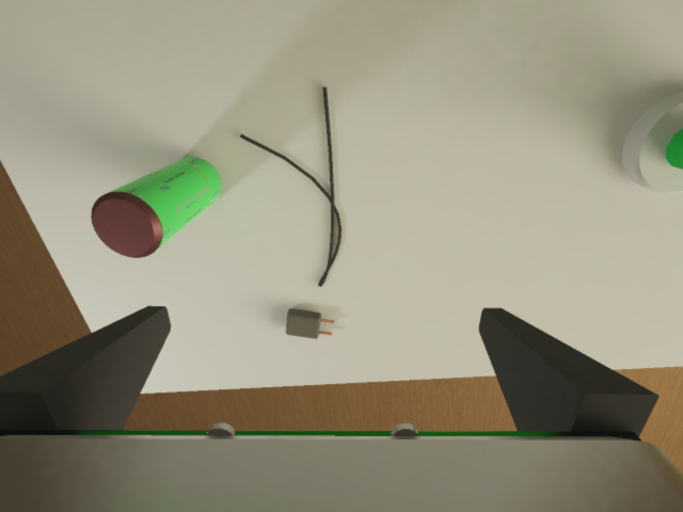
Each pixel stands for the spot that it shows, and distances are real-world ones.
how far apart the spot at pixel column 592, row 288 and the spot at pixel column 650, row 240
74 millimeters
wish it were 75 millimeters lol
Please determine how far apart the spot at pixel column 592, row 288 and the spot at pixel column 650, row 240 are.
74 millimeters
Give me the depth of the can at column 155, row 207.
266 millimeters
